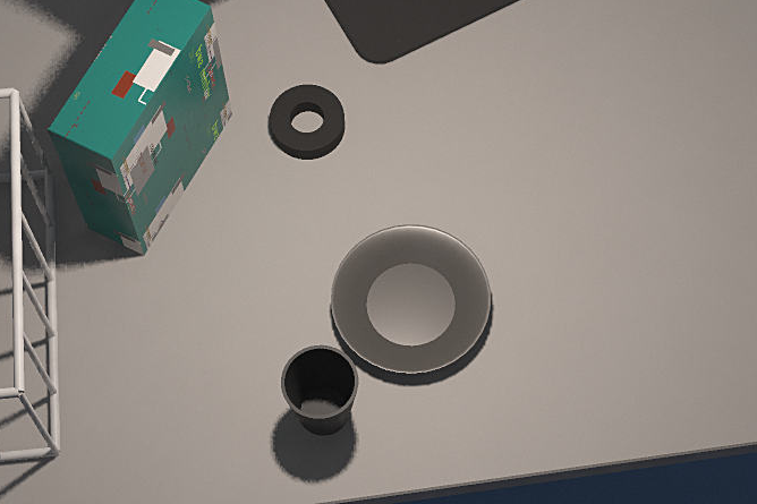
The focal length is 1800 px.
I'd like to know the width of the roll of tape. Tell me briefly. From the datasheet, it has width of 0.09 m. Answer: 0.09 m wide.
